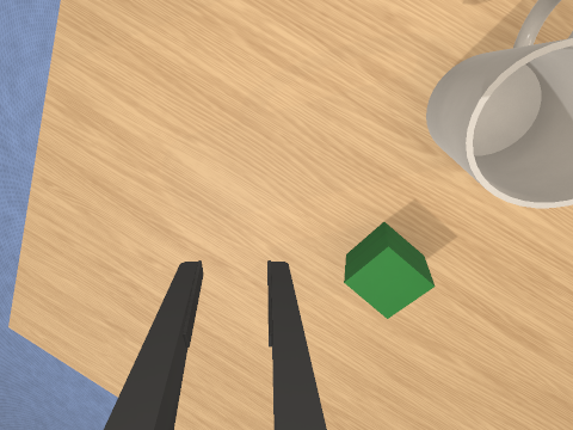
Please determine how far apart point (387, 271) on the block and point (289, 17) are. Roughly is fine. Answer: 22 centimeters
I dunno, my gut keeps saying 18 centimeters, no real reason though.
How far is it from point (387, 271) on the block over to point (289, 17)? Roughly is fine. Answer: 22 centimeters
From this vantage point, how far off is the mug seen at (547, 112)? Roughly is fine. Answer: 24 centimeters
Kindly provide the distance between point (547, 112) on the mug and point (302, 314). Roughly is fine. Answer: 28 centimeters
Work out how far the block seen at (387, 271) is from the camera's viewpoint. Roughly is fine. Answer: 27 centimeters
